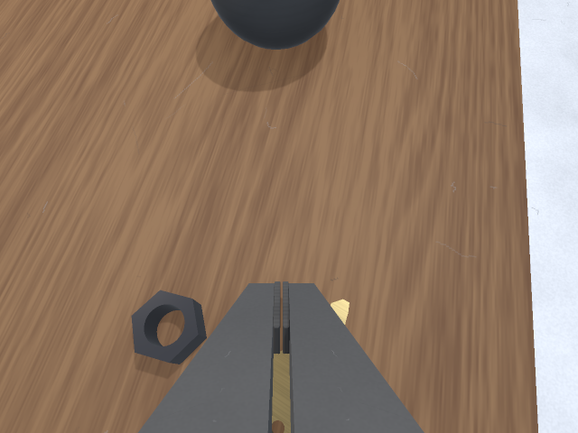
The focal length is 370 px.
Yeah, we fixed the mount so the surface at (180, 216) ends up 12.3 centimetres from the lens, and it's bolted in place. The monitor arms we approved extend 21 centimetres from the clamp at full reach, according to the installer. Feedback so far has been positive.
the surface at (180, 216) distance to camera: 12.3 centimetres.
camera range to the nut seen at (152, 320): 10.4 centimetres.
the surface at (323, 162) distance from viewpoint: 12.8 centimetres.
